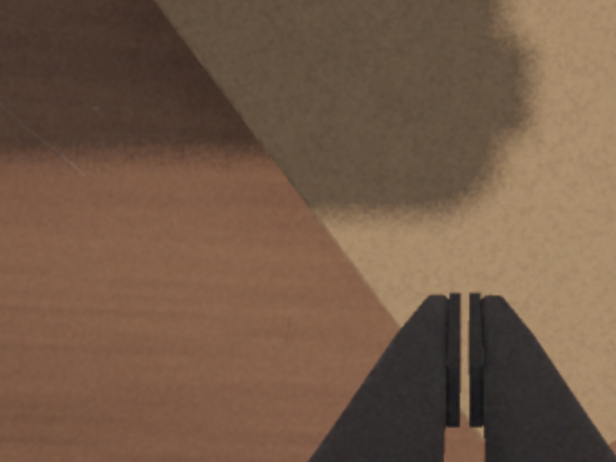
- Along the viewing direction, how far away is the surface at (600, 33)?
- Around 5.6in
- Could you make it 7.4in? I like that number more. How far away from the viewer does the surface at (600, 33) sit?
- Around 5.6in
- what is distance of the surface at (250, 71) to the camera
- Around 6.1in
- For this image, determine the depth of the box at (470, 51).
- Around 5.8in
